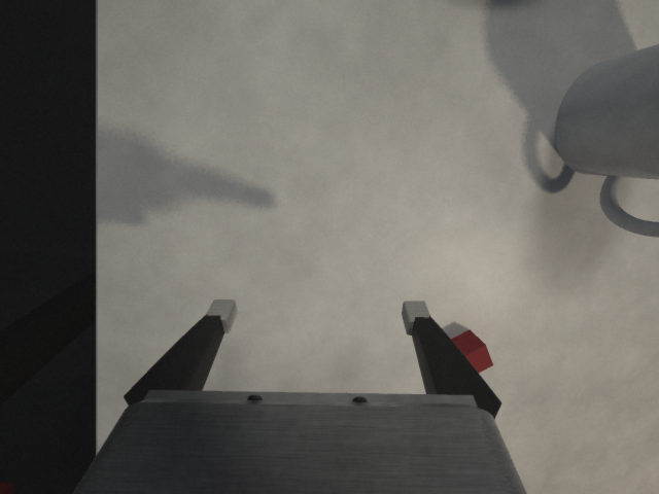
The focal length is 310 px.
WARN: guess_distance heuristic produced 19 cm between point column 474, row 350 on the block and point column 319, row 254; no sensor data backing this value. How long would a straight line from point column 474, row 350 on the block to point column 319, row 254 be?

15.2 cm

